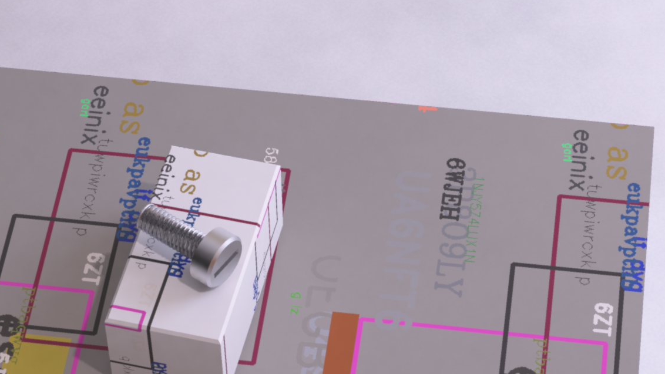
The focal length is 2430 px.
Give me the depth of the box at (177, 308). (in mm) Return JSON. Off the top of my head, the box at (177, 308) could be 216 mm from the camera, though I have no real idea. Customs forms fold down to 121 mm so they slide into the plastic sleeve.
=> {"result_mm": 636}
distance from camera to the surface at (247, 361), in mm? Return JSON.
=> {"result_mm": 659}
